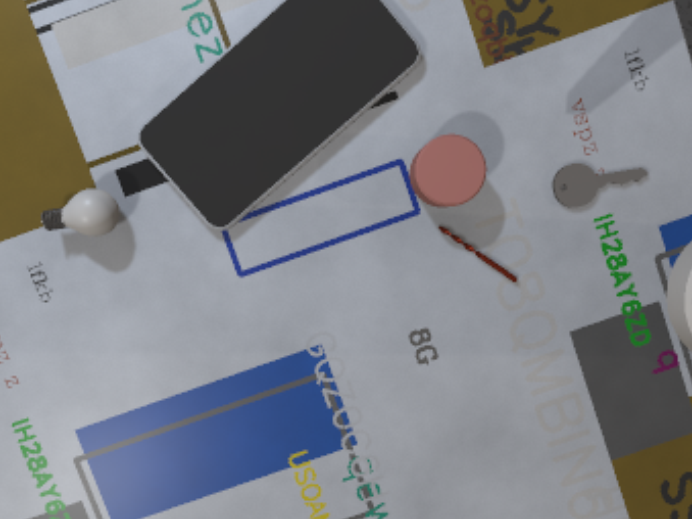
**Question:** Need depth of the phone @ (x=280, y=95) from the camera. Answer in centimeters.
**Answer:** 31.5 cm

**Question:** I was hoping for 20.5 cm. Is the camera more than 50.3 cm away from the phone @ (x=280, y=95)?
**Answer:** no

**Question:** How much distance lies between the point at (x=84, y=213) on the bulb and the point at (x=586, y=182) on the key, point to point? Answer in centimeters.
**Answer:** 28.4 cm

